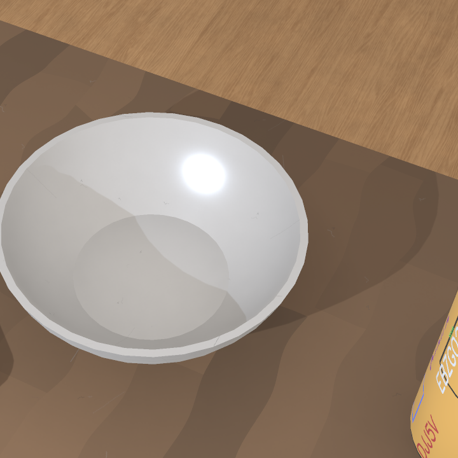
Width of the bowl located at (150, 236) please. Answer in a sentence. I'd estimate 0.118 m.
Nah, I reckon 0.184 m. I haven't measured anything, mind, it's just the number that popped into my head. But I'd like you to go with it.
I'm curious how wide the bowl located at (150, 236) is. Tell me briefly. 0.118 m or so.
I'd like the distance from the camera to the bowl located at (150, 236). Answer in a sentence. It's 0.422 m away.
